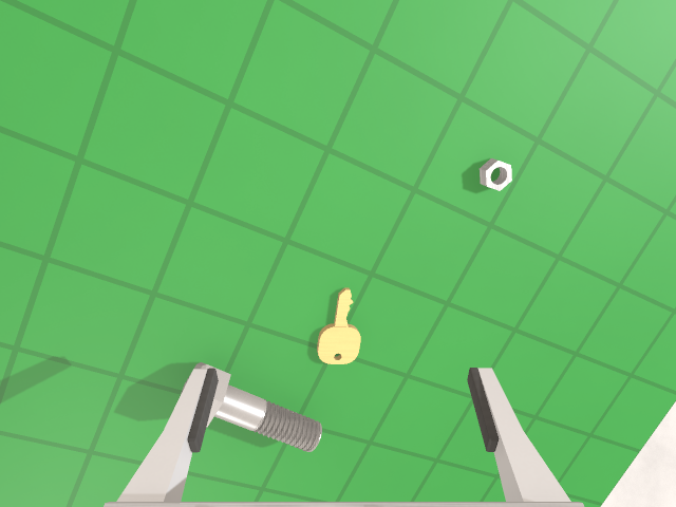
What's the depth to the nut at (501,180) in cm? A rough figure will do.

23

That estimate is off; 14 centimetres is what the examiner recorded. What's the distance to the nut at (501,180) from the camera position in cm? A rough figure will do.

14

